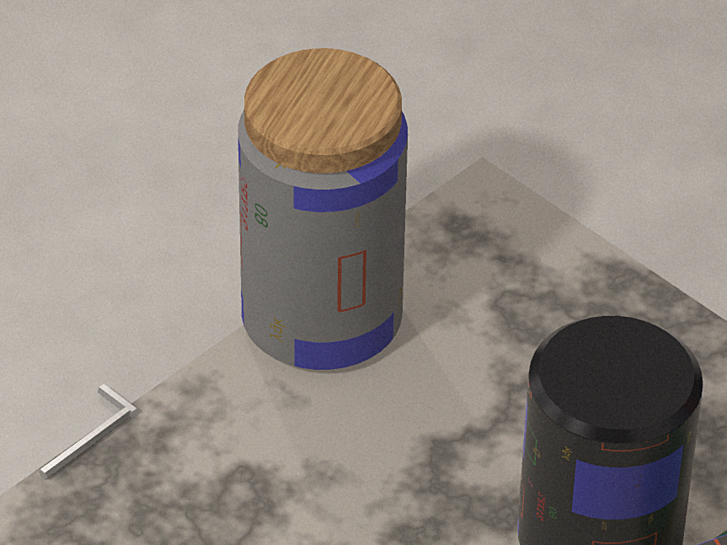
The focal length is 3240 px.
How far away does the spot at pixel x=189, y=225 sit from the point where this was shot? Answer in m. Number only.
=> 1.59
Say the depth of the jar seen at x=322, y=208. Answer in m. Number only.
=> 1.44
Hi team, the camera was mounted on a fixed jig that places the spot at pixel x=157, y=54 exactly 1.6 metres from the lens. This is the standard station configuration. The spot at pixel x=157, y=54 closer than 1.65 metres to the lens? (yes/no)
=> Yes
